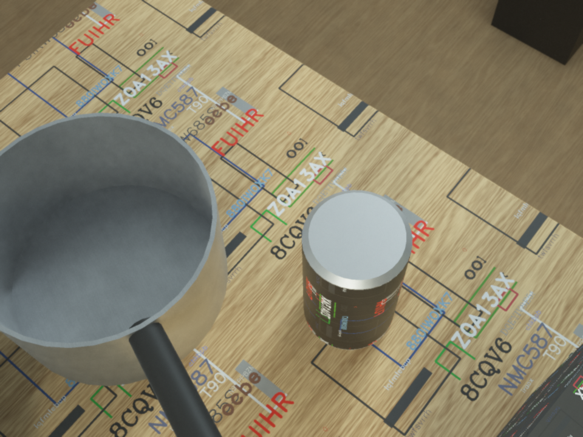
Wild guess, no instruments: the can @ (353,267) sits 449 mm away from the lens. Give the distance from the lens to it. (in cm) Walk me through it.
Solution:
Actual size ~ 6.3 cm
Edges: (302, 270), (405, 270)
Size in pixels = 405 - 302 = 103 px
Focal length ~ 750 px
Distance = focal length * actual size / size in pixels = 750 * 6.3 / 103 = 45.9 cm
